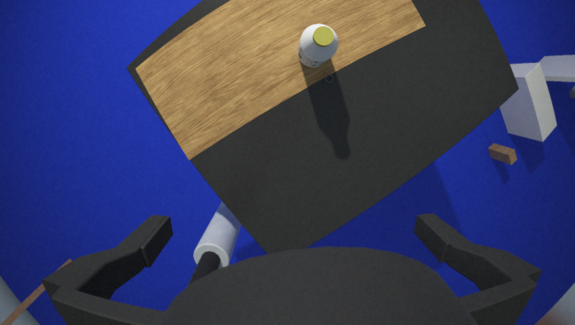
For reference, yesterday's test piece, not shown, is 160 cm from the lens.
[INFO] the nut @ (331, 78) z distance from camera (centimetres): 50.6
